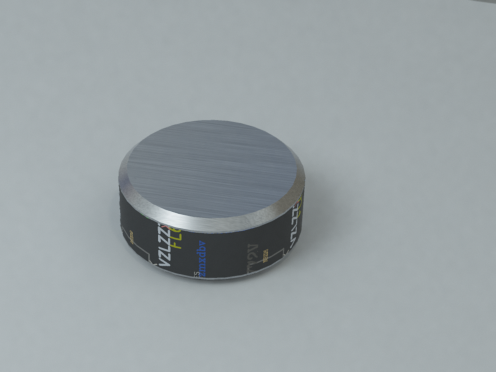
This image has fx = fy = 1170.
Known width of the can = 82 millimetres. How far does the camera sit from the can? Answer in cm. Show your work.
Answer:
True size ≈ 8.2 cm (from the question)
Endpoints: (119, 200), (303, 200)
Size in the image = 303 - 119 = 184 px
Distance = focal length · true size / size in the image = 1170 · 8.2 / 184 = 52.1 cm
